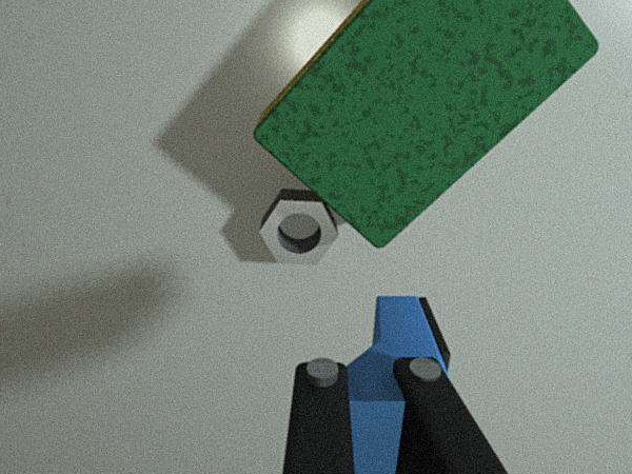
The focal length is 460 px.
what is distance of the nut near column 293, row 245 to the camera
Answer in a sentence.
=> In camera coordinates, the nut near column 293, row 245 has a depth of 0.227 m.
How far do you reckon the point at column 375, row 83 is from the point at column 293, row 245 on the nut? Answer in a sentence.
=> Between the point at column 293, row 245 on the nut and the point at column 375, row 83, the distance is 0.09 m.
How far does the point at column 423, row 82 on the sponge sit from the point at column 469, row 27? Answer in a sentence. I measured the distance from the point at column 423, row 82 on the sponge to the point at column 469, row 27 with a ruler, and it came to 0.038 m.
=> As the crow flies, the point at column 423, row 82 on the sponge to the point at column 469, row 27 is 0.038 m.
